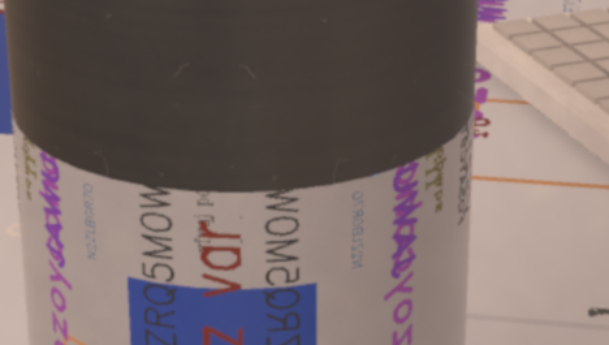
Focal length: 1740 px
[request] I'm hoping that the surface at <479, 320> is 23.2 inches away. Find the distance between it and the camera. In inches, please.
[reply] Around 22.3 inches.
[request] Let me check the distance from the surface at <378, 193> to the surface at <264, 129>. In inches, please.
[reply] Around 1 inch.
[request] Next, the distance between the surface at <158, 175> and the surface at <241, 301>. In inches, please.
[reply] Around 1.1 inches.
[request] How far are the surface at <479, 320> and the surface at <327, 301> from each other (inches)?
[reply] Around 10.5 inches.
